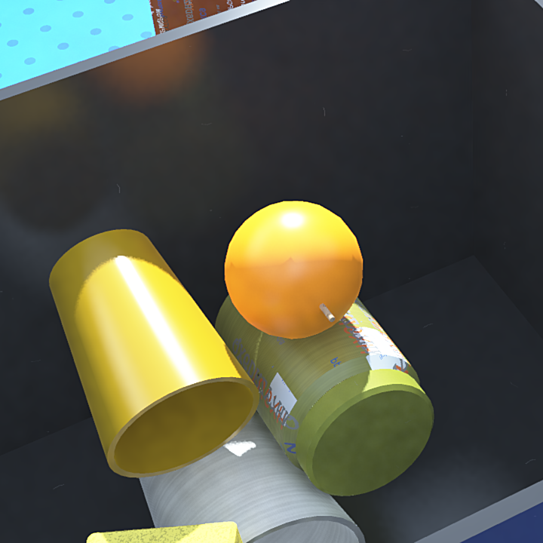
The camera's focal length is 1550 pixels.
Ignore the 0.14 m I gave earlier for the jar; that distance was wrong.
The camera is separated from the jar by 0.67 m.
